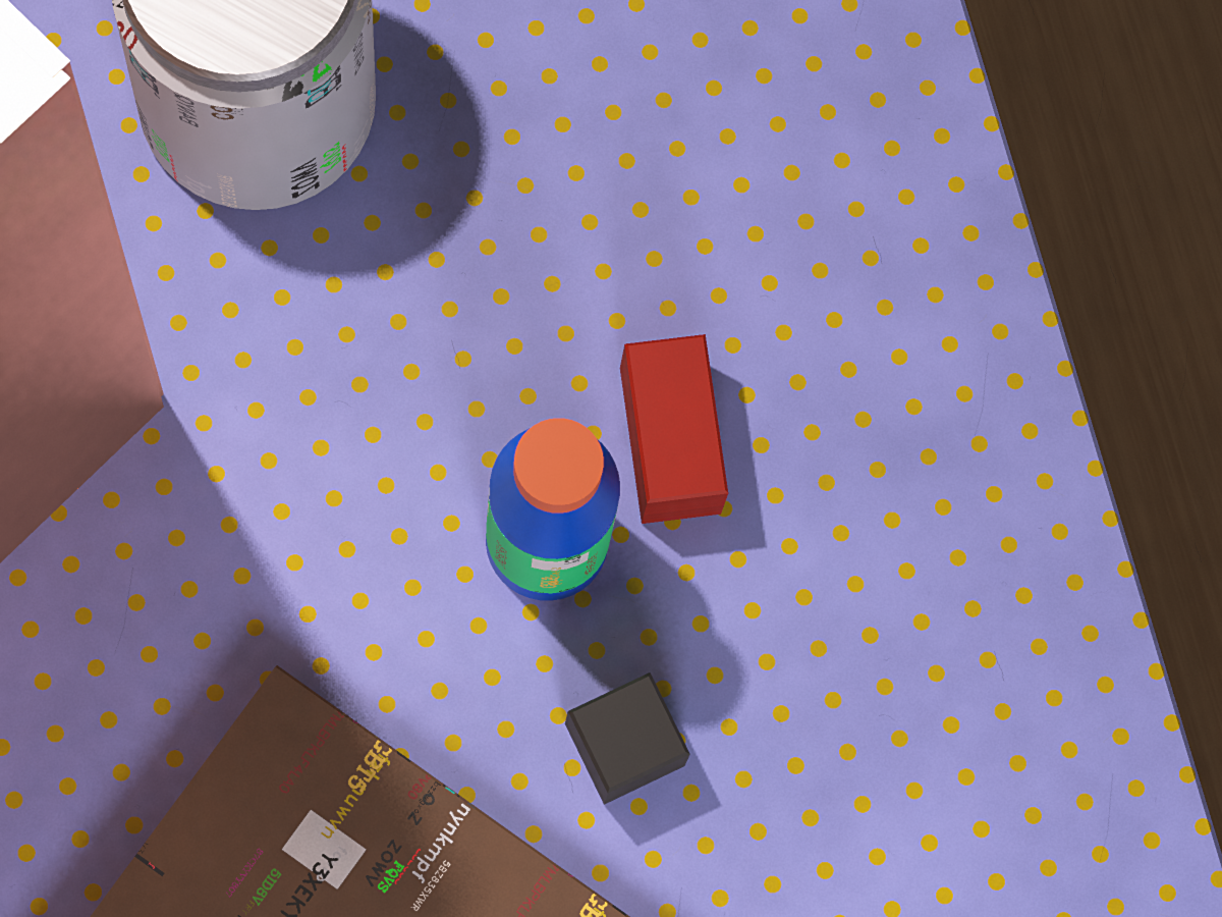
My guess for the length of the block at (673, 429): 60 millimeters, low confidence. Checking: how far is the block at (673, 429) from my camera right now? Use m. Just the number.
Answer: 1.38
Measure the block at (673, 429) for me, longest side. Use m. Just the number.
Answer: 0.07
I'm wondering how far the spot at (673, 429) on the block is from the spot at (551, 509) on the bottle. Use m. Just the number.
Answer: 0.11
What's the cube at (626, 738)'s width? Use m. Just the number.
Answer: 0.04
